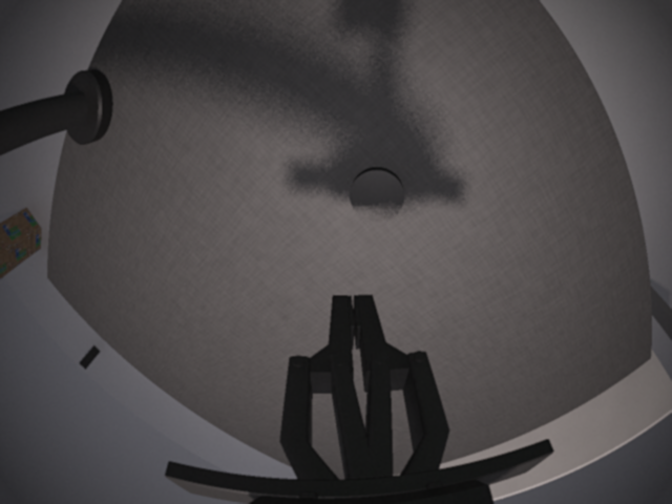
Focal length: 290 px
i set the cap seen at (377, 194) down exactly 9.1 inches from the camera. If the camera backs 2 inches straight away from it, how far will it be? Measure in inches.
11.1 inches.
